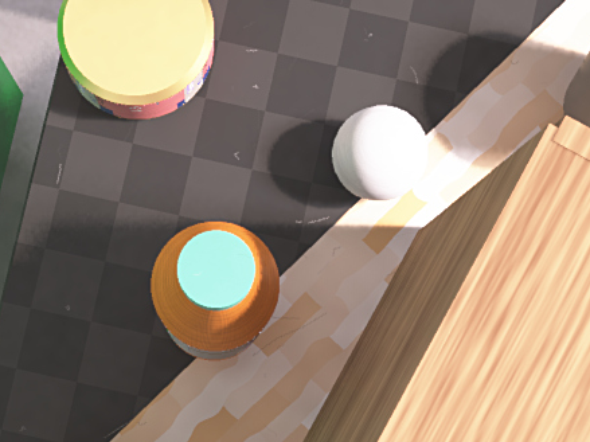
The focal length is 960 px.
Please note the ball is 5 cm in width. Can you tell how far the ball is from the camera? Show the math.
Actual size ~ 5.0 cm (from the question)
Edge pixels: (332, 153), (426, 153)
Apparent size = 426 - 332 = 94 px
Depth = focal length * actual size / apparent size = 960 * 5.0 / 94 = 51.1 cm
